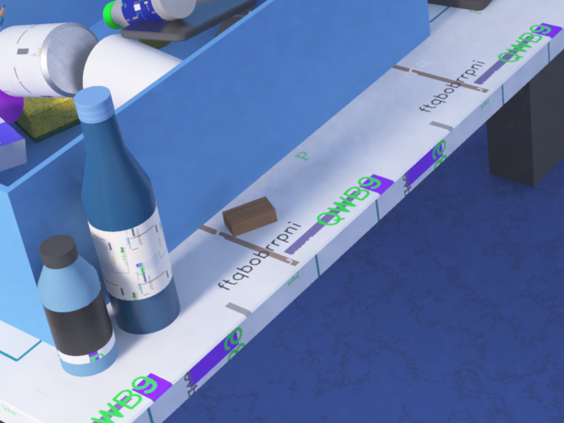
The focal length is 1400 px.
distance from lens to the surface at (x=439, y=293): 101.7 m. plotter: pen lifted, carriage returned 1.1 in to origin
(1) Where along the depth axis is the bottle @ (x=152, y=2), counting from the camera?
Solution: Estimated at 54.3 in.
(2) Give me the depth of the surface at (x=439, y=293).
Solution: I think there's been a mix-up: it looks like 101.7 in, not 101.7 m.
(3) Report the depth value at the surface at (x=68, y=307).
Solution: 45.5 in.
